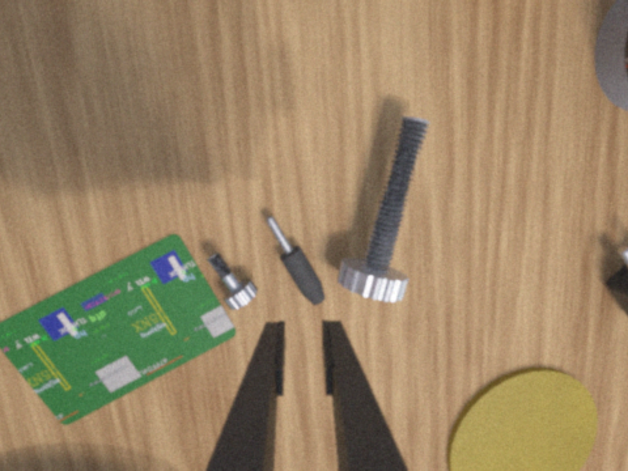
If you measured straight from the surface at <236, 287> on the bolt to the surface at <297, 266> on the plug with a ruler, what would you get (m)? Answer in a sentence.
It comes to 0.027m.
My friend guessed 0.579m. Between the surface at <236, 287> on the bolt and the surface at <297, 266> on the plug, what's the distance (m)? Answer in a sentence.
That's roughly 0.027m.
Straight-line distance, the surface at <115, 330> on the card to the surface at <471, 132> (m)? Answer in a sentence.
My estimate is 0.176m.
